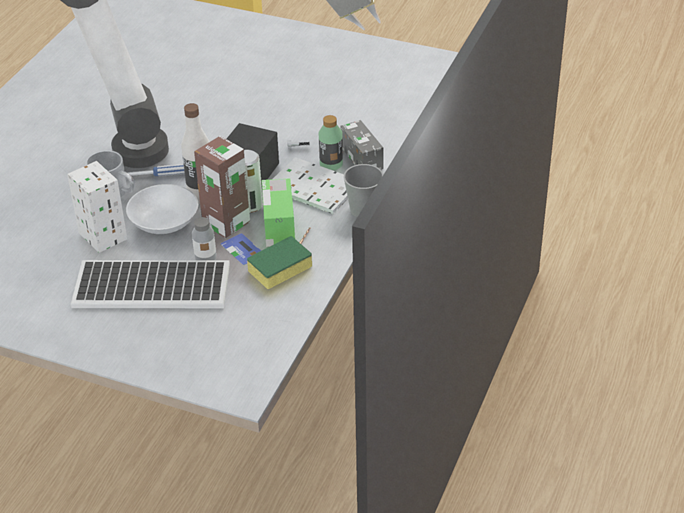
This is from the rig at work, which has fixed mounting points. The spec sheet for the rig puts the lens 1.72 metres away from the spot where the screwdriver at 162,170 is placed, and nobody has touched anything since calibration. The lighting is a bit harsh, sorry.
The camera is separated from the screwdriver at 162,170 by 1.72 metres.
